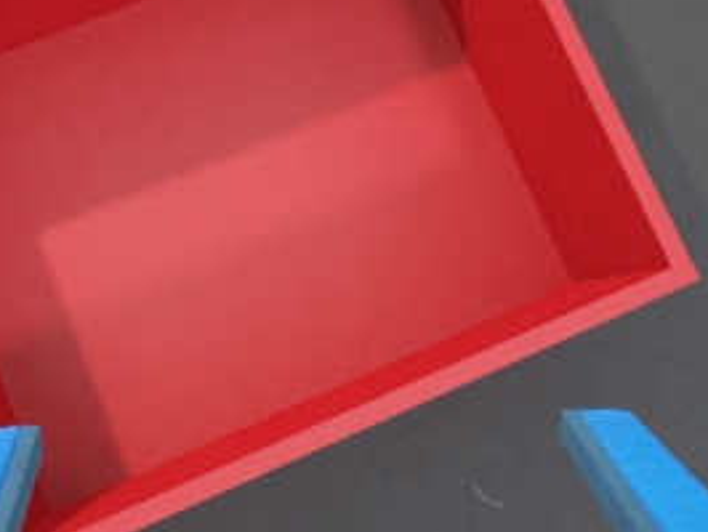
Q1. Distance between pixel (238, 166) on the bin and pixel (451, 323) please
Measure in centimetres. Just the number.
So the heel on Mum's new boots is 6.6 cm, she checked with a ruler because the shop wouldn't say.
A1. 10

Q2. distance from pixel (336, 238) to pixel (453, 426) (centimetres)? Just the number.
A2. 8.2

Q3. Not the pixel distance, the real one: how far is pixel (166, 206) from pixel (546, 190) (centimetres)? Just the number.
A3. 14.3

